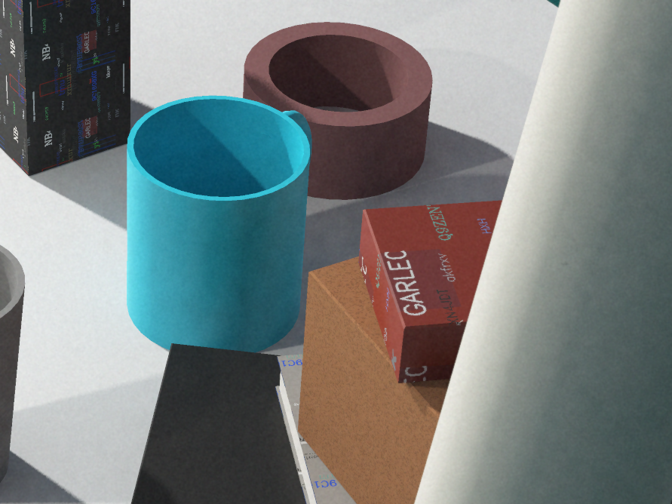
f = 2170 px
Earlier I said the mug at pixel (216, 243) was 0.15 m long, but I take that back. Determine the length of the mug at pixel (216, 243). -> roughly 0.123 m
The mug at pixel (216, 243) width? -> roughly 0.085 m
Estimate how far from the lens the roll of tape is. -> roughly 1.228 m
